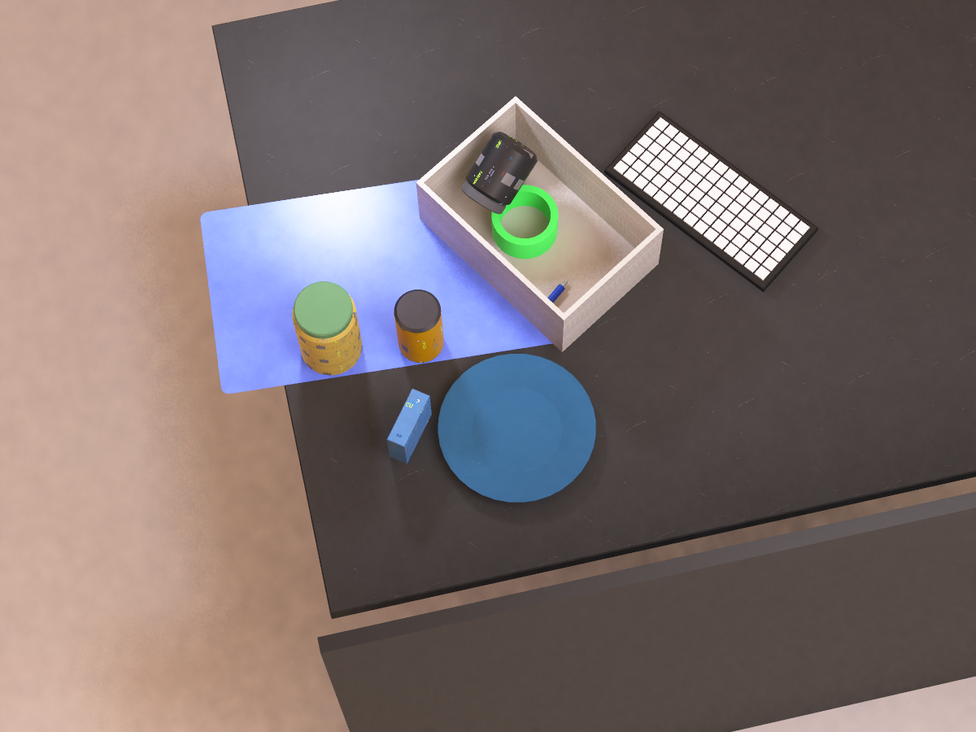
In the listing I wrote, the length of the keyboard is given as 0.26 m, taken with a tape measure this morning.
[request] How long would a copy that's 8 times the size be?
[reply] Going by the figure you gave, it's 2.08 m.
